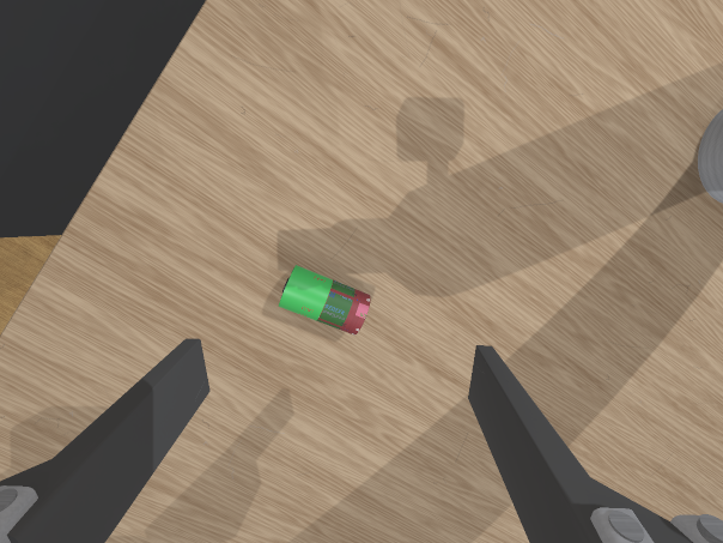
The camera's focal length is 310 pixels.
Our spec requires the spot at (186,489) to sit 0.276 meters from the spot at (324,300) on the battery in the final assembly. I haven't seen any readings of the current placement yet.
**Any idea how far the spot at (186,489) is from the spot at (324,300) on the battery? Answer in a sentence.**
The direct distance between the spot at (324,300) on the battery and the spot at (186,489) works out to 0.211 meters.

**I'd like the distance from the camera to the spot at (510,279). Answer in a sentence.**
Along the camera's viewing axis, the spot at (510,279) is 0.263 meters out.

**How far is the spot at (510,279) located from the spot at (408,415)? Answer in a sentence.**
Between the spot at (510,279) and the spot at (408,415), the distance is 0.148 meters.

